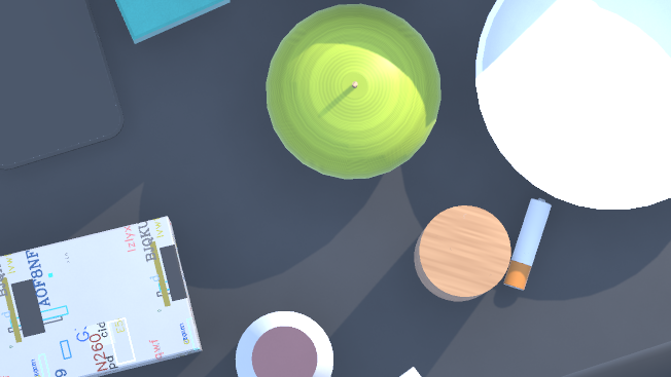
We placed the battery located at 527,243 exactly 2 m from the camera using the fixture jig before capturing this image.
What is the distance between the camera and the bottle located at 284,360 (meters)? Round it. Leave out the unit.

1.9

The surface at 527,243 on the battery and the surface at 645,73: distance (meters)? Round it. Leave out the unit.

0.1

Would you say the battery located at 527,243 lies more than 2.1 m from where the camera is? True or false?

False.

